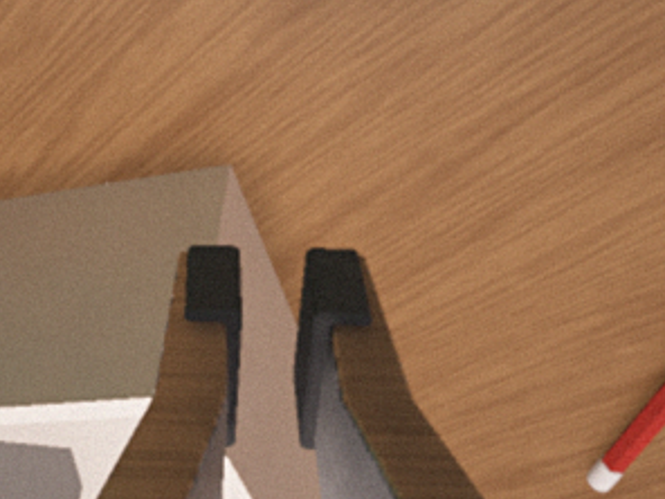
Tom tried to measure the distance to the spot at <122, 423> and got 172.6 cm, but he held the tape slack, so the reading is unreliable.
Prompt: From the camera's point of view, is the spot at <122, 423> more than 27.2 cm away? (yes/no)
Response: Yes.

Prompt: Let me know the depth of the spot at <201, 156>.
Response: 24.8 cm or so.

